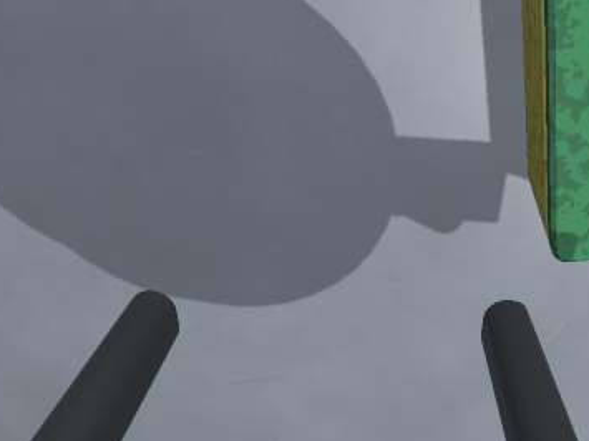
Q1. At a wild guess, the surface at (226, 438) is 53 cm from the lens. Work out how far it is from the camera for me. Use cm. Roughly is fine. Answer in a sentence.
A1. The distance between the lens and the surface at (226, 438) is 23 cm.

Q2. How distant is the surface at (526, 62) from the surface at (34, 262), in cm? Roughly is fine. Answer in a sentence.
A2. The direct distance between the surface at (34, 262) and the surface at (526, 62) works out to 17 cm.

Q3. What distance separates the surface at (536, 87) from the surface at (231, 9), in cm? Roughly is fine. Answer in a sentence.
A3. Going straight from the surface at (536, 87) to the surface at (231, 9) covers 8 cm.

